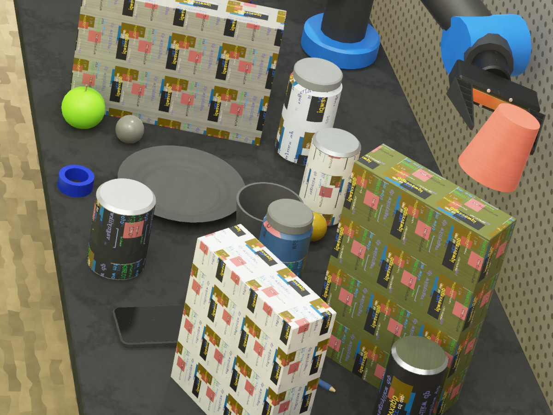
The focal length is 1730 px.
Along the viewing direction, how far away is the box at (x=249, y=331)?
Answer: 6.2 feet
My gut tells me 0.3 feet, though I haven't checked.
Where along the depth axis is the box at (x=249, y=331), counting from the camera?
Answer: 6.2 feet
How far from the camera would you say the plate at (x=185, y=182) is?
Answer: 7.7 feet
